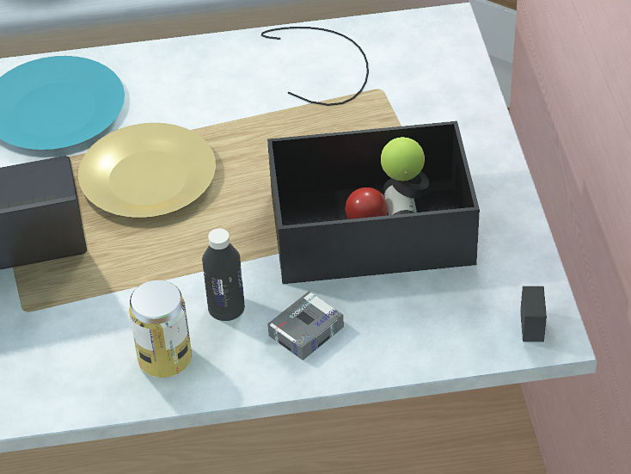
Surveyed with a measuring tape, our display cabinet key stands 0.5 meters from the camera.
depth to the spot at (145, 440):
3.31 meters
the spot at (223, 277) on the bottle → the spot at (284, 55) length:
0.64 meters
